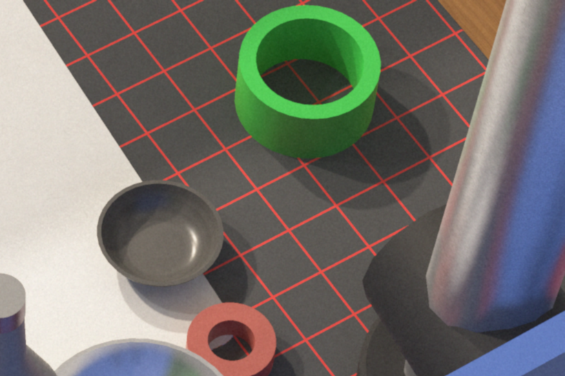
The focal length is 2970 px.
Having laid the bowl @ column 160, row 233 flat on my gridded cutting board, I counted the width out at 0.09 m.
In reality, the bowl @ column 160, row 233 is 0.09 m wide.
